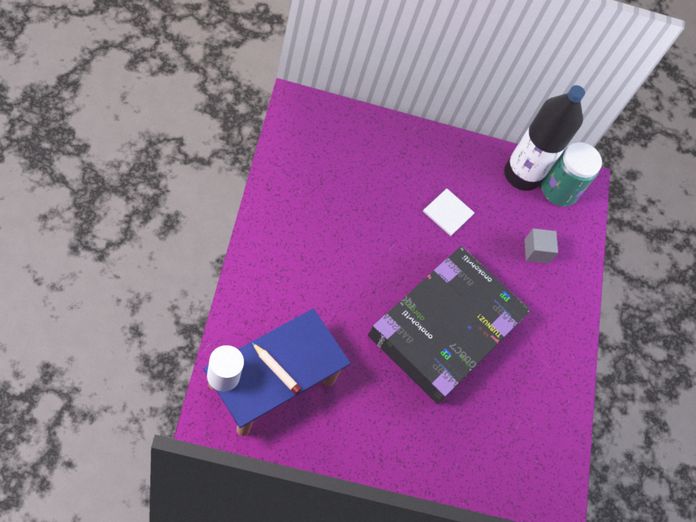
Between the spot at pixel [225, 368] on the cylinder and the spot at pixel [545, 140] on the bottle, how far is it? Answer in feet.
approx. 2.7 feet
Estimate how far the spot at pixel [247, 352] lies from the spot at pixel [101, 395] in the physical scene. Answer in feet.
approx. 3.5 feet
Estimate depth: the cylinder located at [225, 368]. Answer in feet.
approx. 5.4 feet
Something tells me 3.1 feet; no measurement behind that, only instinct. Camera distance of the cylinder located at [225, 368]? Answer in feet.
approx. 5.4 feet
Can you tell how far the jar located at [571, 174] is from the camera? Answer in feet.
approx. 6.7 feet
